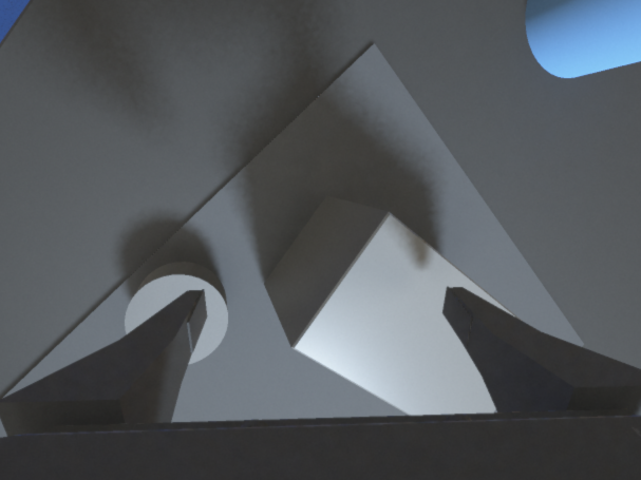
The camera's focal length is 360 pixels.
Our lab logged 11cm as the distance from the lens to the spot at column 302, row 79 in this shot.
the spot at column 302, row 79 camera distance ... 11cm
